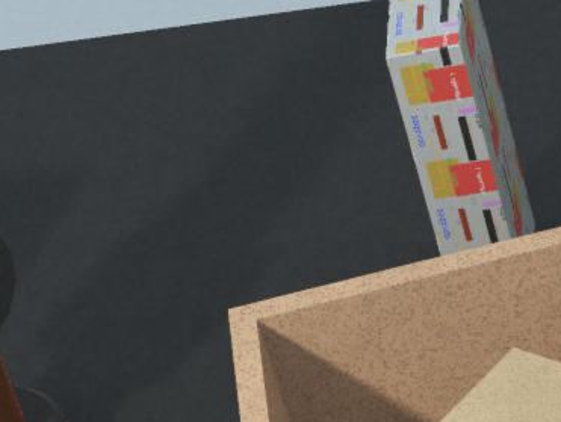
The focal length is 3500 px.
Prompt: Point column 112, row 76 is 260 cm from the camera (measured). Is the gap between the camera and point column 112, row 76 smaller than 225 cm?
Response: nope

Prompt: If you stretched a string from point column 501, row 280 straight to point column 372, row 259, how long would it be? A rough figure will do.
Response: It comes to 29 cm.

